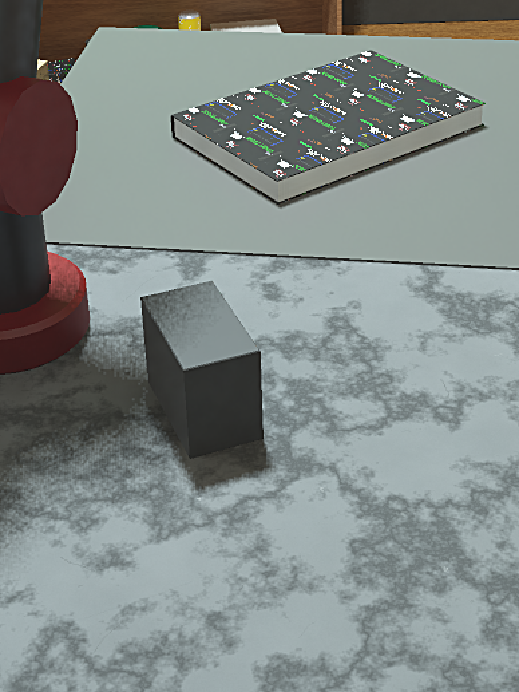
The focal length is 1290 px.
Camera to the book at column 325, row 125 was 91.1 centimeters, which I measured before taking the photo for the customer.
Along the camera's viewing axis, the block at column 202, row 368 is 62.2 centimeters out.
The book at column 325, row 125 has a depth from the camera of 91.1 centimeters.
